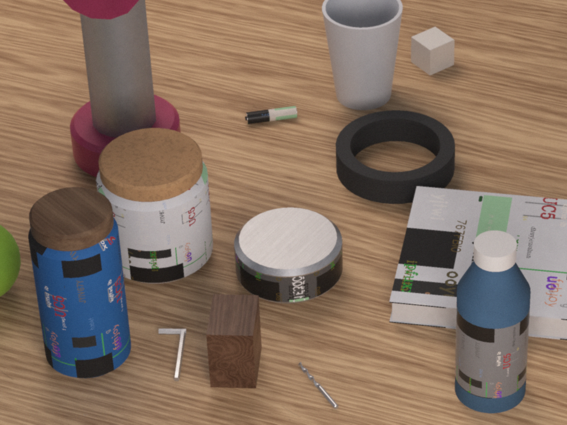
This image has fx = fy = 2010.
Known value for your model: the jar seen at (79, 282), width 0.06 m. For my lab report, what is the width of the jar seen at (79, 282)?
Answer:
0.06 m
